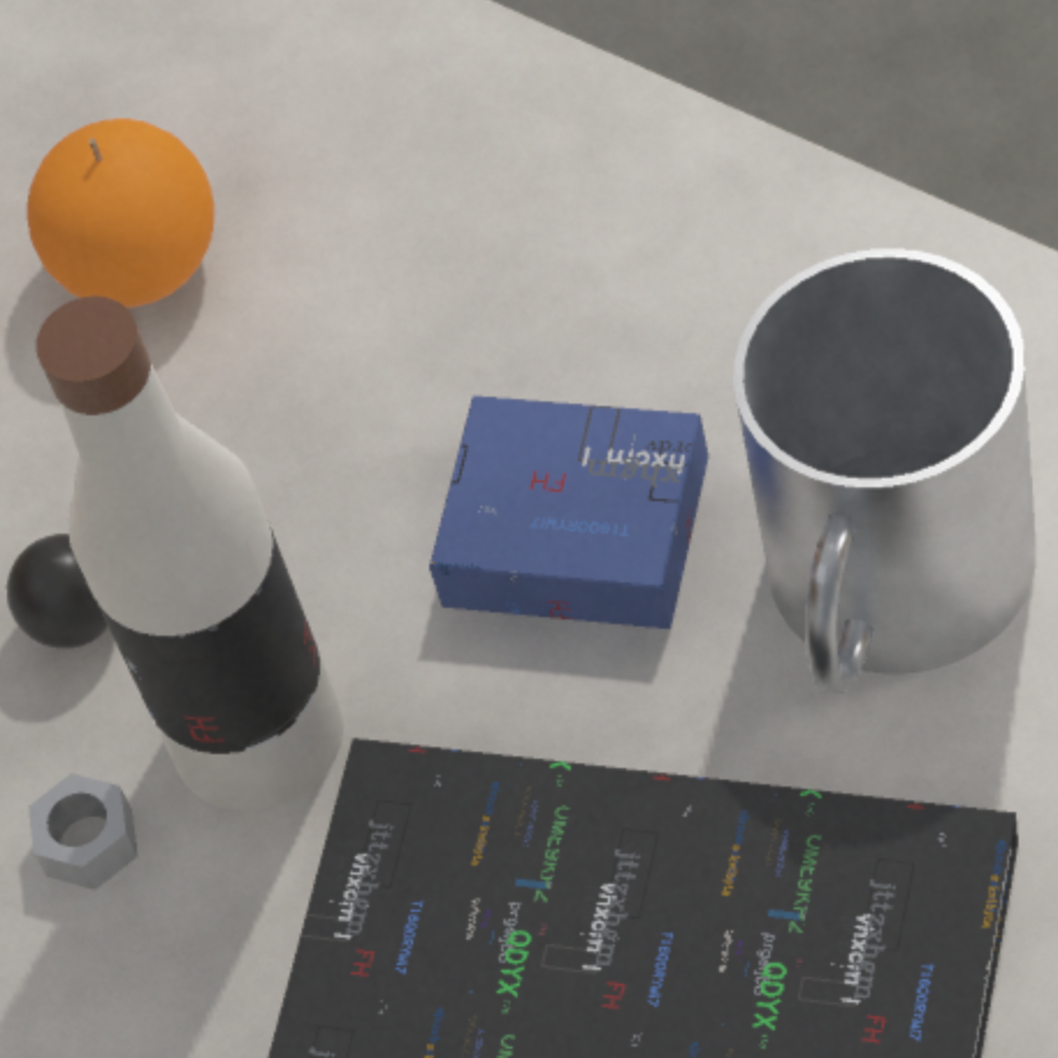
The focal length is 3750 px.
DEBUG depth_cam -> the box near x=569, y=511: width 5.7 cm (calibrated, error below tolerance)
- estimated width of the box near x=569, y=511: 5.7 cm
